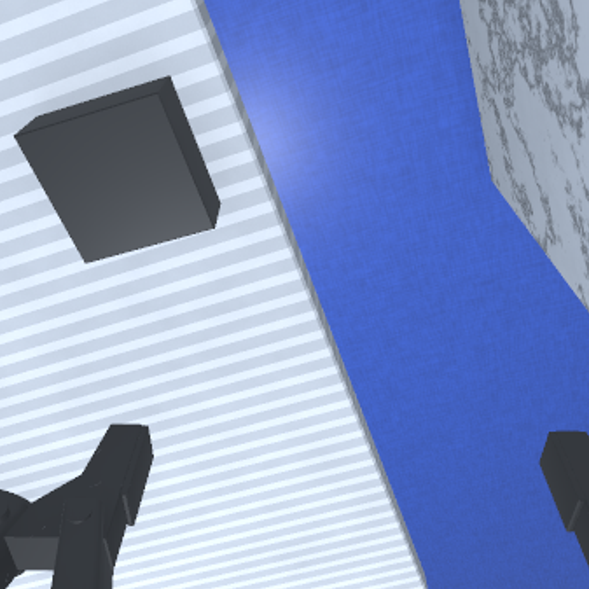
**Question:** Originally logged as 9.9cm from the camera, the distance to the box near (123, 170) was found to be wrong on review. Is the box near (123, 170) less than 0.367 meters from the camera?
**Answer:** yes

